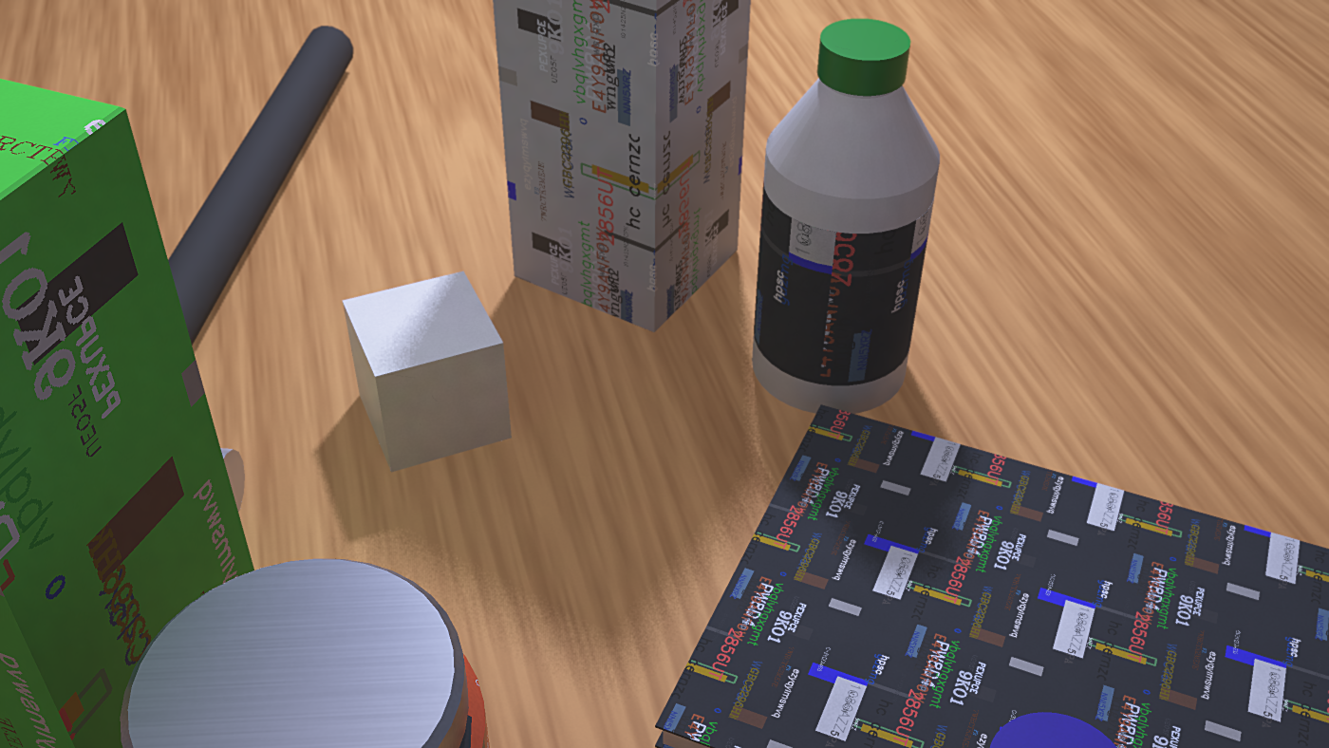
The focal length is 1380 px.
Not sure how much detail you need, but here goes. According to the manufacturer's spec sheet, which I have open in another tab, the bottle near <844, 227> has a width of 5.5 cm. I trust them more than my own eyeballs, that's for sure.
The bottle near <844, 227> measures 5.5 cm across.
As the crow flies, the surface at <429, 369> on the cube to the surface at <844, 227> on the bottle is 14.1 cm.
